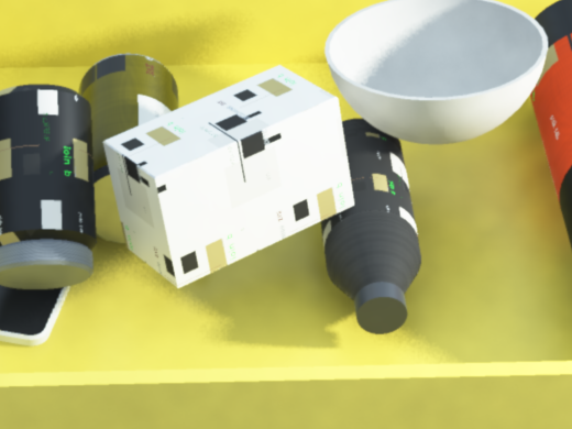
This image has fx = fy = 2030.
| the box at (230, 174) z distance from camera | 1.169 meters |
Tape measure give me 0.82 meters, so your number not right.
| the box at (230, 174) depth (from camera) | 0.82 meters |
